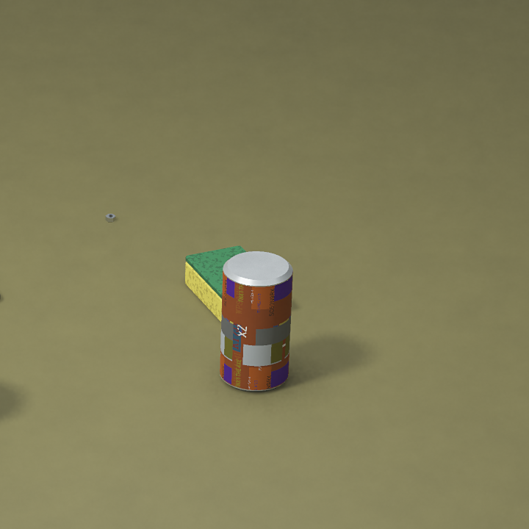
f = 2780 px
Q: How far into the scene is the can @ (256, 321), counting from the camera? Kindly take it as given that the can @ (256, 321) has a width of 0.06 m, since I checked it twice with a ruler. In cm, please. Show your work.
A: True span = 6.0 cm, as given
Opposite edges: (221, 320), (290, 323)
Span in pixels = sqrt((290 - 221)^2 + (323 - 320)^2) = 69 px
Distance from the camera = focal length * true span / span in pixels = 2780 * 6.0 / 69 = 241.7 cm
